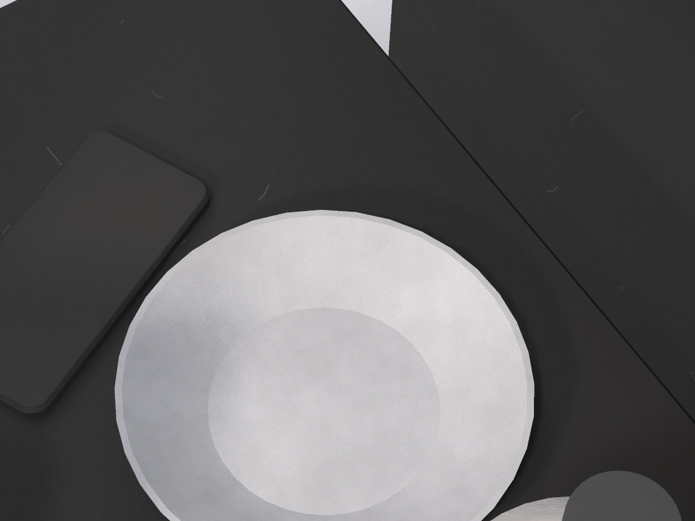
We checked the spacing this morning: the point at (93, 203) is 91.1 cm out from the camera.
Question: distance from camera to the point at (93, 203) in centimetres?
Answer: 91.1 cm.

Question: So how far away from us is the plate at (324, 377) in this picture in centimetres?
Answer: 87.2 cm.

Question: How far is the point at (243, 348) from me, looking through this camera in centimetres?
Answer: 87.9 cm.

